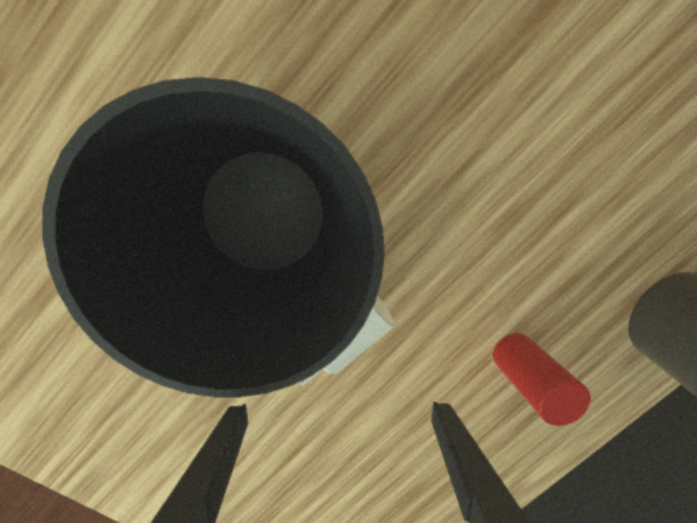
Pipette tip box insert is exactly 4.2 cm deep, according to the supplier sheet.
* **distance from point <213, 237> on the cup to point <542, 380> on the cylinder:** 17.4 cm
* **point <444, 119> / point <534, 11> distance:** 5.9 cm
